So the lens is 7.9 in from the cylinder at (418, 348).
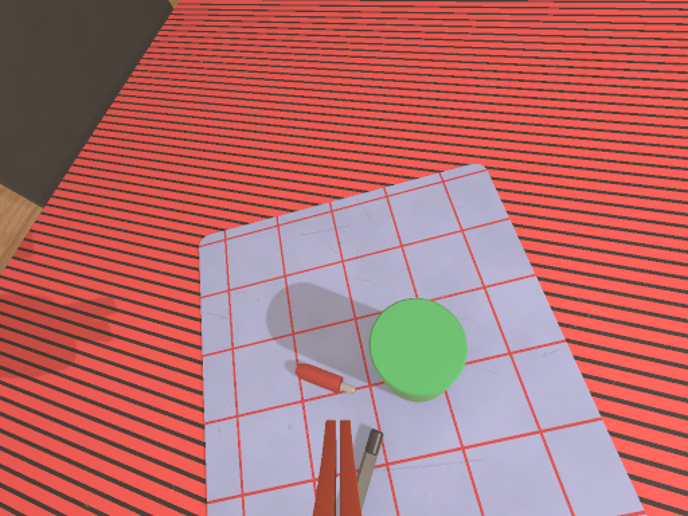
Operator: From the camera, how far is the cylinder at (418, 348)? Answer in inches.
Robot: 7.9
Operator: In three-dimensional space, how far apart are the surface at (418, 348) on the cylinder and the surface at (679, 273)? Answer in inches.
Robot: 8.4
